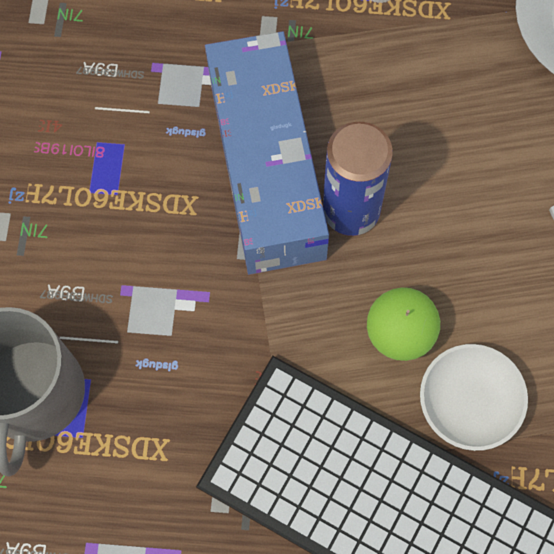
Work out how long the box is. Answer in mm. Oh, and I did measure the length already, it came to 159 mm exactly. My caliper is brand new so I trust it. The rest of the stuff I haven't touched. 159 mm
